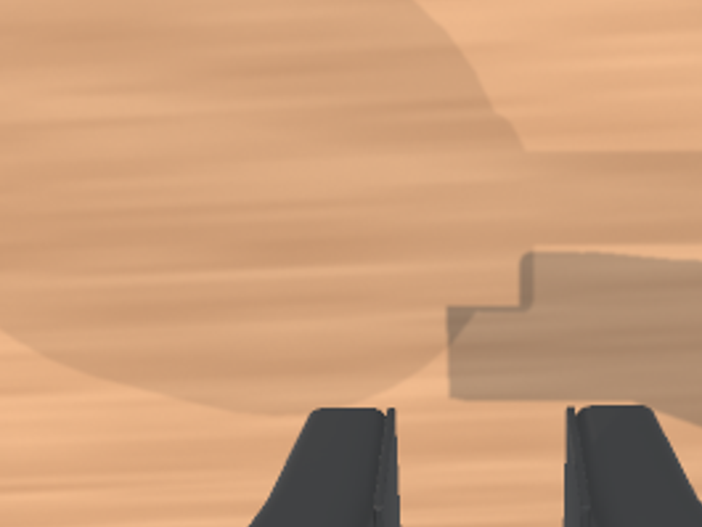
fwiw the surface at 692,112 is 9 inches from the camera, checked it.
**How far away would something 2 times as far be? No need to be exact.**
18 inches

